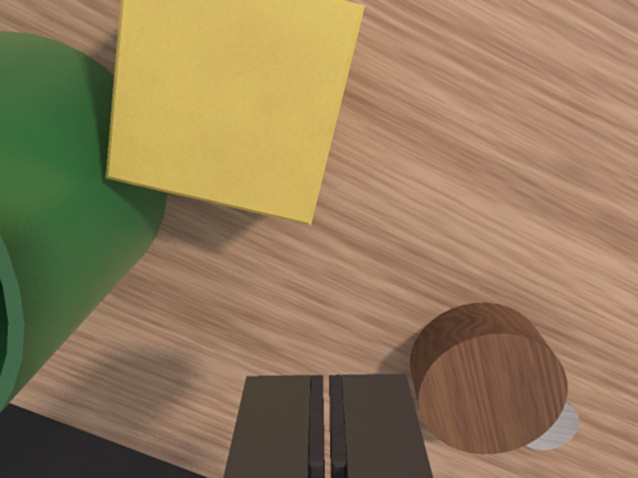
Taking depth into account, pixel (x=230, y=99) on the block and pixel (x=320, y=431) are 7 centimetres apart.
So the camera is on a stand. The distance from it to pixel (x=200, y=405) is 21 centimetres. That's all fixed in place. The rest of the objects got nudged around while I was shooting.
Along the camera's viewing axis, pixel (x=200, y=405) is 21 centimetres out.
